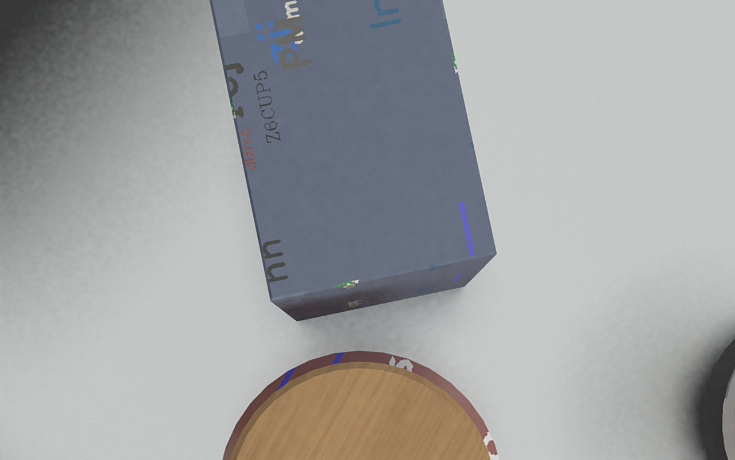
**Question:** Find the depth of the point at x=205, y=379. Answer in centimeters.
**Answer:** Estimated at 66.1 cm.

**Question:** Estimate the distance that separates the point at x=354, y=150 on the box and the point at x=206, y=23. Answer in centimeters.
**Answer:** About 19.9 cm, straight-line.

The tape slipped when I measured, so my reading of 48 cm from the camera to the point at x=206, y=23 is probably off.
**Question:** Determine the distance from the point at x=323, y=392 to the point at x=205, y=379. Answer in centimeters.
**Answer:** That's roughly 15.7 cm.

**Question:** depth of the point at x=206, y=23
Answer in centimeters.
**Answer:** It's about 67.3 cm away.

